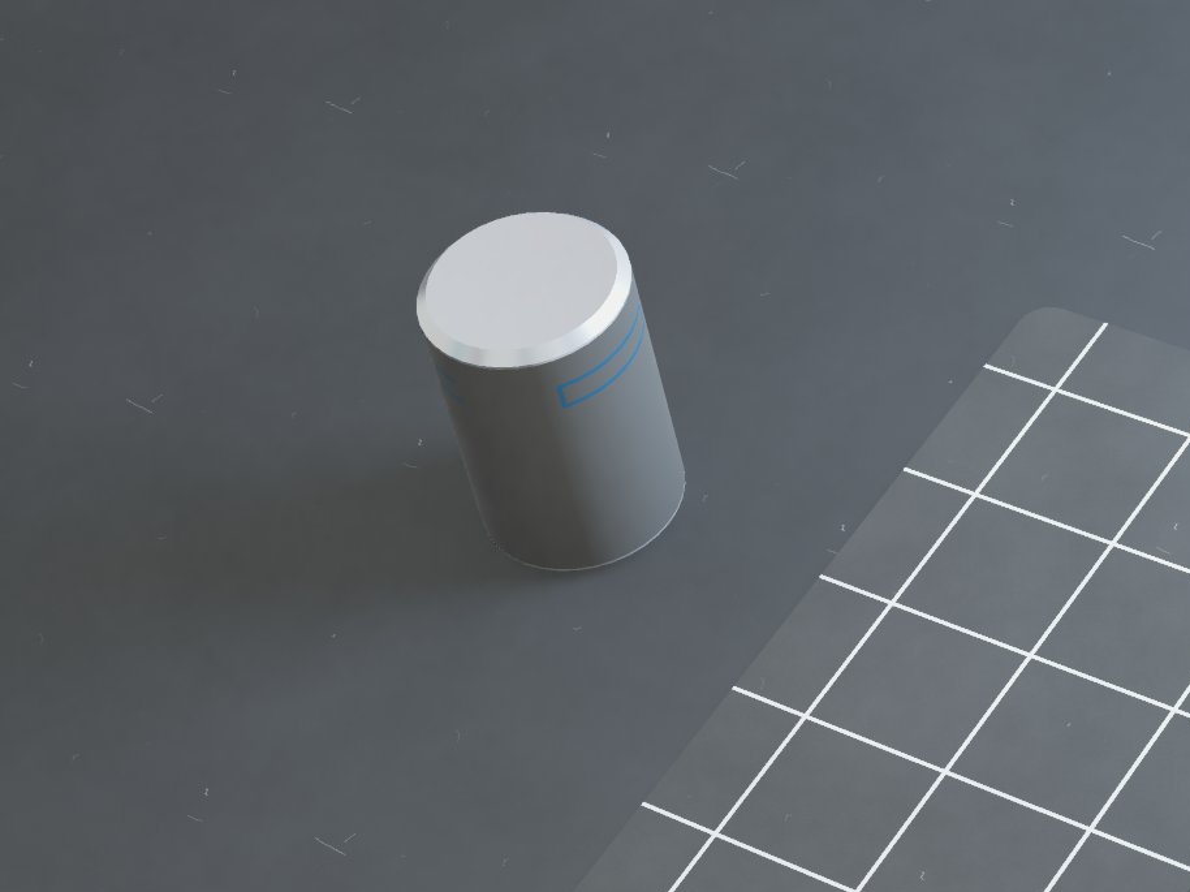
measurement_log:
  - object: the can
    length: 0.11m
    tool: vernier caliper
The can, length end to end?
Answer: 0.11m.
